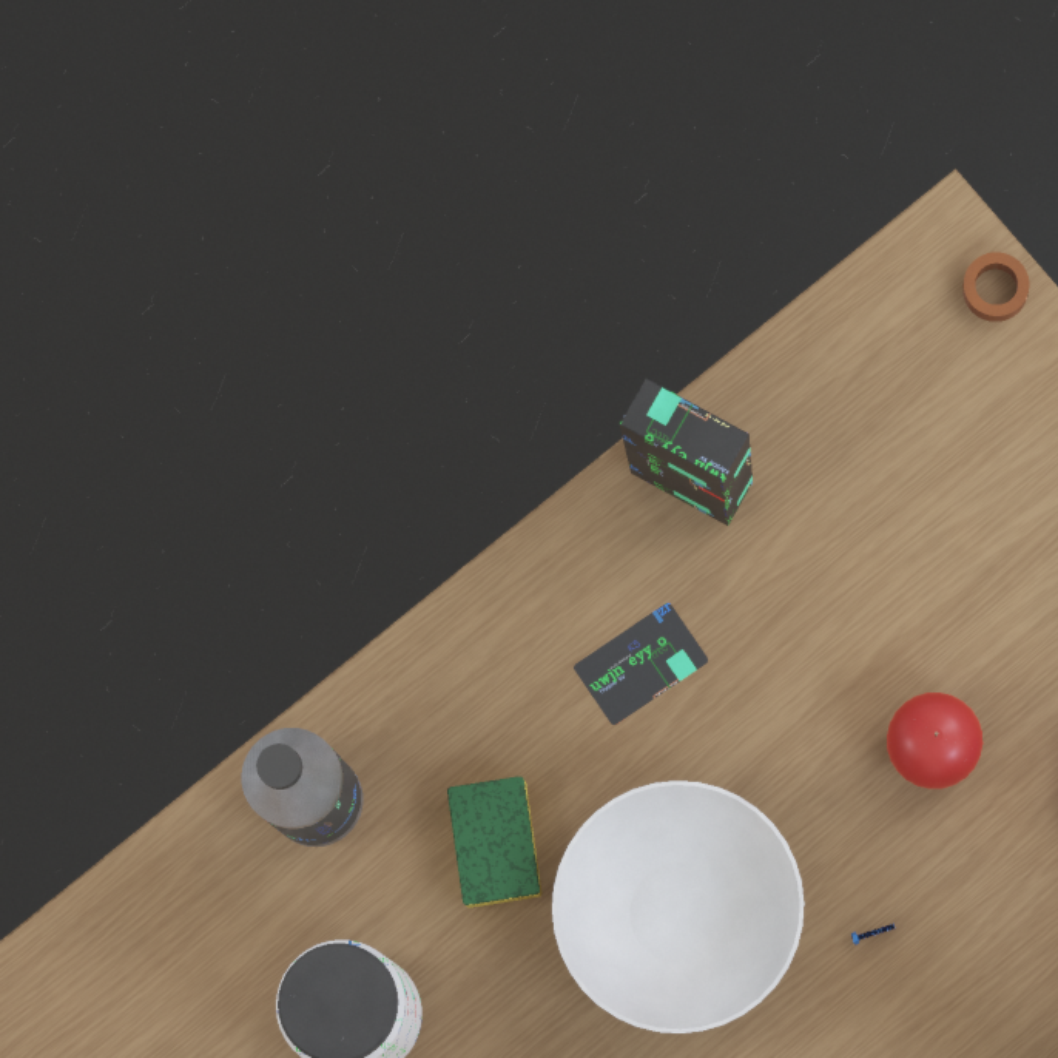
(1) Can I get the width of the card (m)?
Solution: 0.05m
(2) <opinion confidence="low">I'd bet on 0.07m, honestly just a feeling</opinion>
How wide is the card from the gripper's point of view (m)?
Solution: 0.05m
